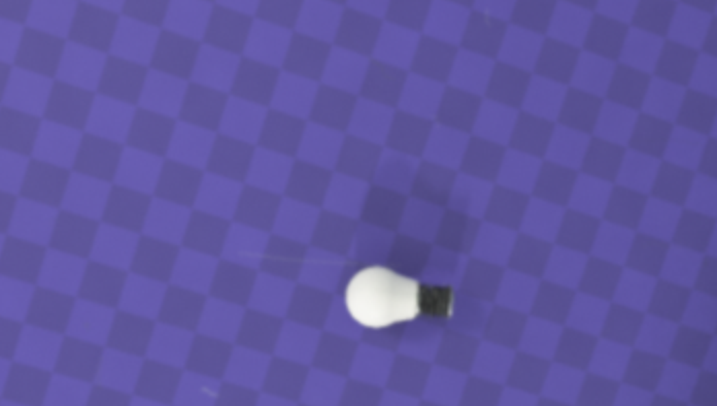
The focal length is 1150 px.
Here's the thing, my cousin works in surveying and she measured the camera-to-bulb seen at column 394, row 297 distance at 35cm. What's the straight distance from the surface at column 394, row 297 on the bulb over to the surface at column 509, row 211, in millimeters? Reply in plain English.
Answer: 47 mm
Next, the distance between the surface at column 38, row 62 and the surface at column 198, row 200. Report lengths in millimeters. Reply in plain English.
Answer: I get 61 mm.
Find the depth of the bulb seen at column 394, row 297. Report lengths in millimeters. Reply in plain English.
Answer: That's 350 mm.
